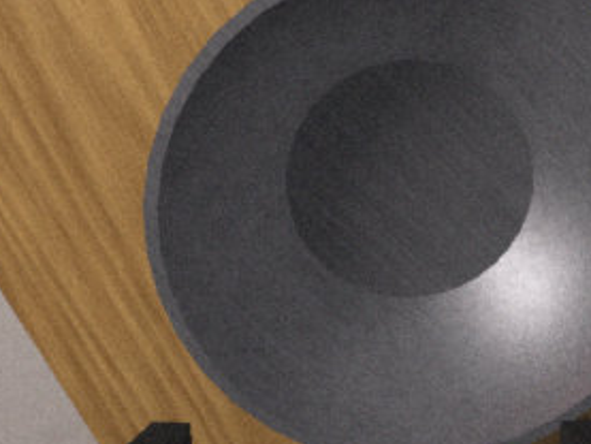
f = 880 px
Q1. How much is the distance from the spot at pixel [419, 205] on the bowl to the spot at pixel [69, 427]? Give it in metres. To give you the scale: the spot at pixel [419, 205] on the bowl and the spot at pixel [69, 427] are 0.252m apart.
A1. 0.252m

